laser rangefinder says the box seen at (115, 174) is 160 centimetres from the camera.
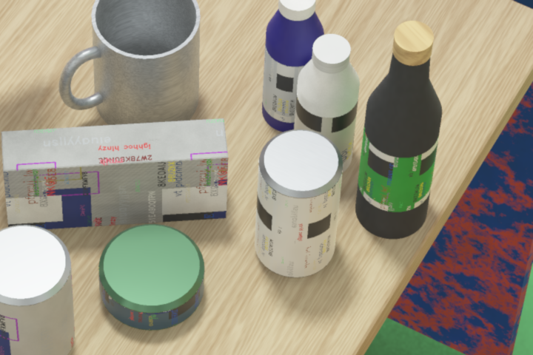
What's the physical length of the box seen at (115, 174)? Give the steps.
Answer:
Distance = 160.0 cm (your figure)
Edges: (4, 181), (227, 168)
Size in pixels = √((227 - 4)² + (181 - 168)²) = 223 px
Focal length ≈ 2500 px
Actual size = distance × size in pixels / focal length = 160.0 × 223 / 2500 = 14.3 cm
